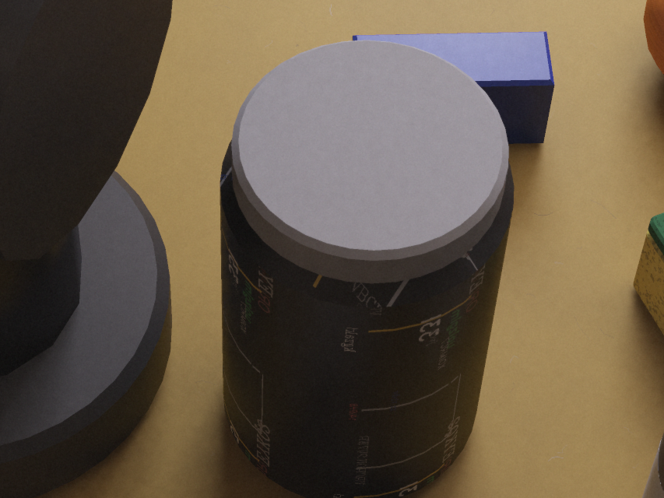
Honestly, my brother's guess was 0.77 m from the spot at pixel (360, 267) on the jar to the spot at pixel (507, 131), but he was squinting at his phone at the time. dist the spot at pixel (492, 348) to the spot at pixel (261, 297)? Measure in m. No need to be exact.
It's about 0.14 m.

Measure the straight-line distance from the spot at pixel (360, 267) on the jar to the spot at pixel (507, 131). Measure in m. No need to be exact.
Around 0.2 m, point to point.

